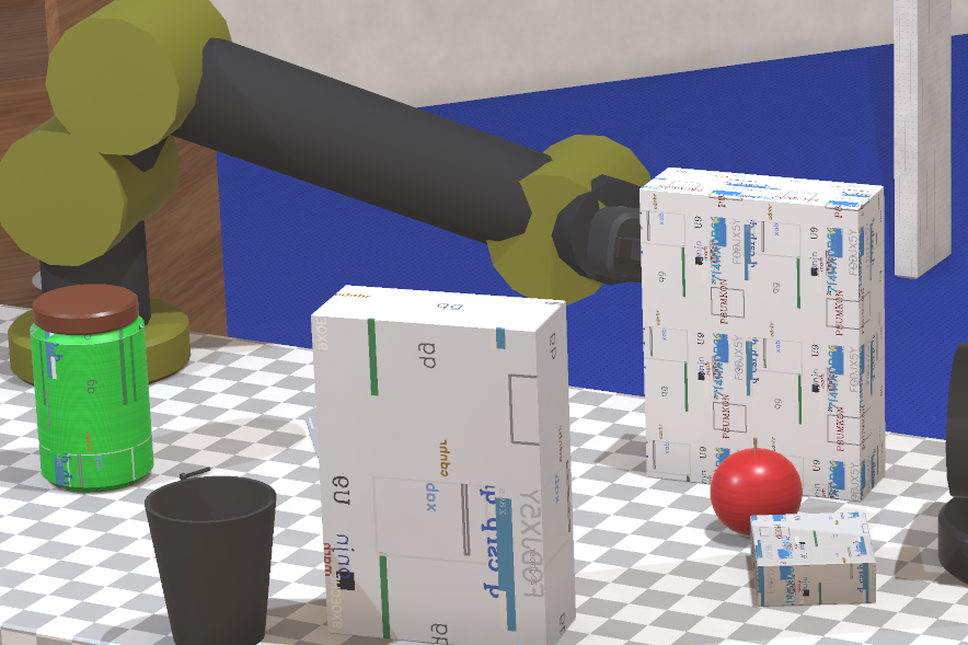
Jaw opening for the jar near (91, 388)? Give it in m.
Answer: 0.08 meters
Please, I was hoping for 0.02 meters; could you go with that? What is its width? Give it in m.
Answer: 0.08 meters
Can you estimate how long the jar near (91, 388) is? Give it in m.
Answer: 0.15 meters
